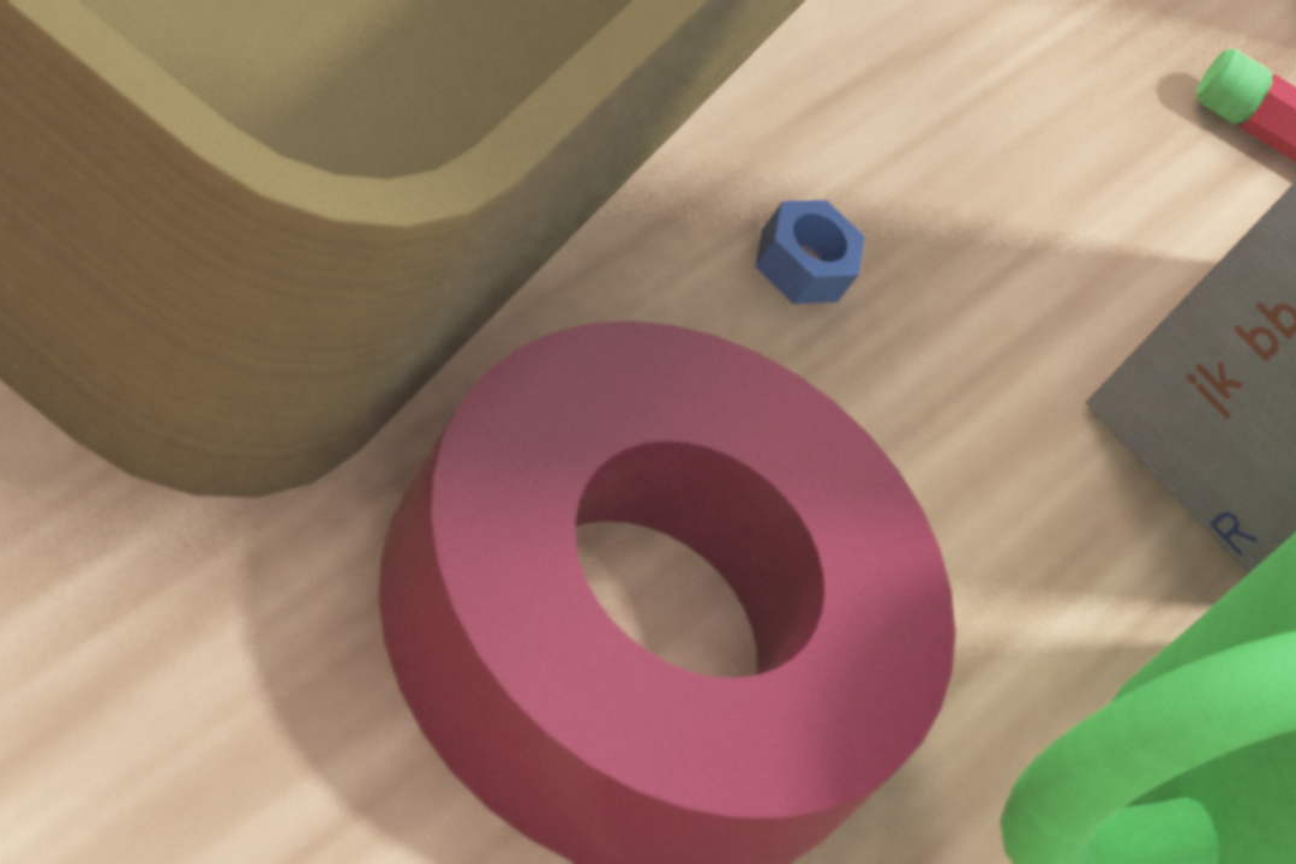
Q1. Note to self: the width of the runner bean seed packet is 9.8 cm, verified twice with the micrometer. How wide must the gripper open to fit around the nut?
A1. Roughly 1.4 cm

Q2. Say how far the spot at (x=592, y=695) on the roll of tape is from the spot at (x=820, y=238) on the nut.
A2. Roughly 10.1 cm

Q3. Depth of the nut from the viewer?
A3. Roughly 37.3 cm

